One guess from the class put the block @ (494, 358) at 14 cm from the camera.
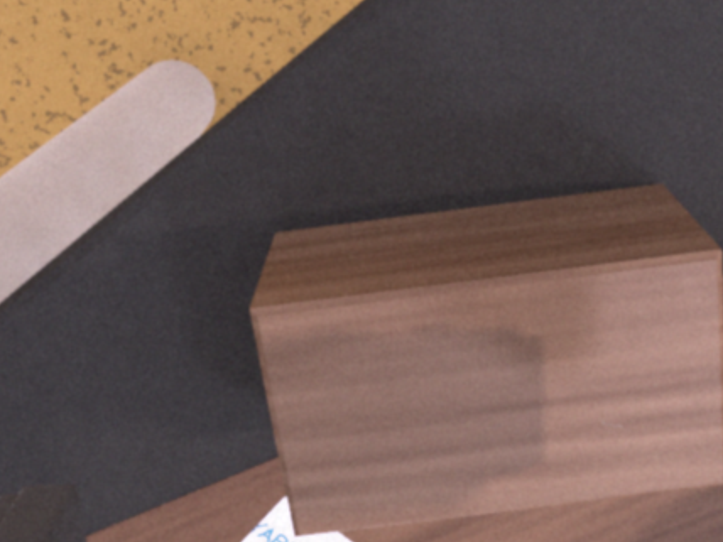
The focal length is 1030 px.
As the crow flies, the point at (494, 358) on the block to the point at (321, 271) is 3 cm.
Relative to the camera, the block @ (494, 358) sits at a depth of 16 cm.
